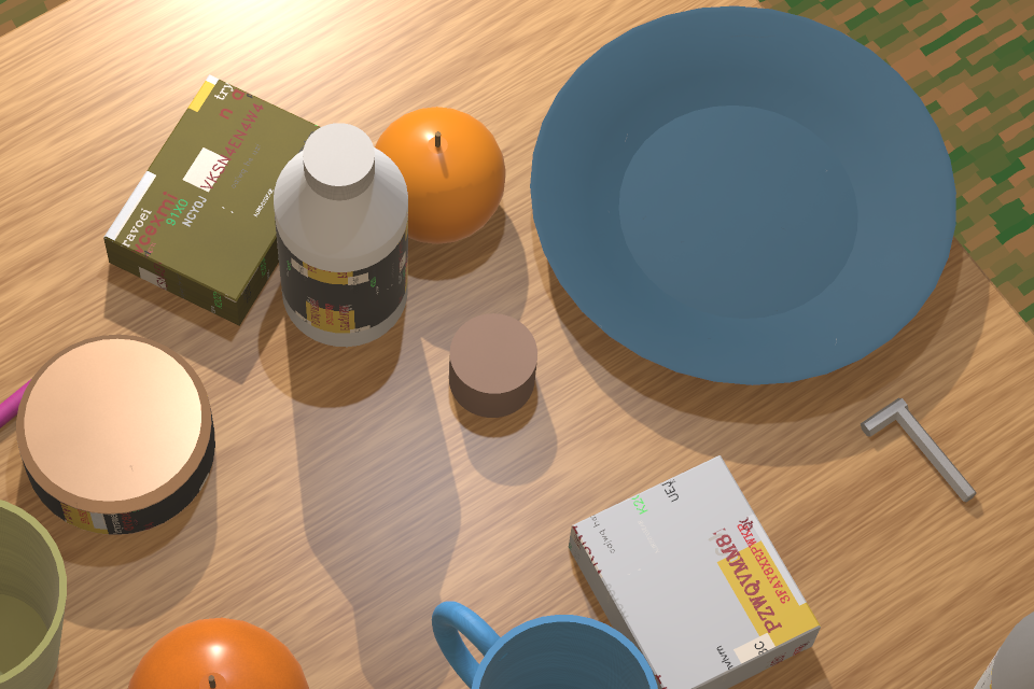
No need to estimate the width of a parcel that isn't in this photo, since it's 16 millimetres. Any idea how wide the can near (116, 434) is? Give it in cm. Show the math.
Distance from the camera: about 117.6 cm
Opposite edges: (22, 458), (210, 411)
Span in the image = sqrt((210 - 22)^2 + (458 - 411)^2) = 194 px
Focal length: about 2700 px
True span = distance from the camera * span in the image / focal length = 117.6 * 194 / 2700 = 8.4 cm
